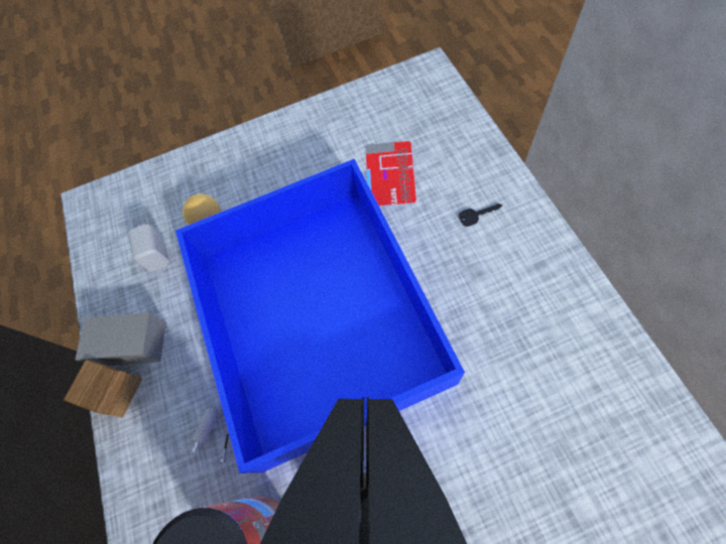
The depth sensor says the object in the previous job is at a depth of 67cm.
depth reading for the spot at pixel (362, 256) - 46.5cm
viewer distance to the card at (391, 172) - 50.7cm
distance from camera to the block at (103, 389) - 39.7cm
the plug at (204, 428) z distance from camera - 40.1cm
